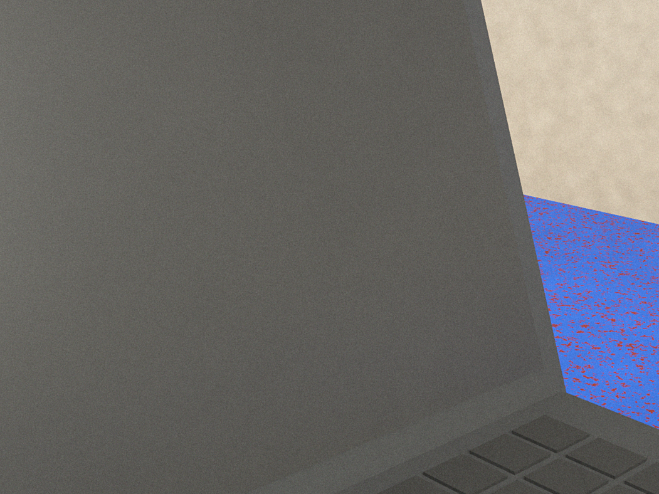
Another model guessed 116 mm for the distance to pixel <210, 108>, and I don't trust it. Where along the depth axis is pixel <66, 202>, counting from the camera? 243 mm from the camera.
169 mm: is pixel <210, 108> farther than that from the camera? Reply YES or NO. YES.
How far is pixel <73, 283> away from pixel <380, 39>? Close to 121 mm.
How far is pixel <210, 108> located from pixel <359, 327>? My estimate is 71 mm.
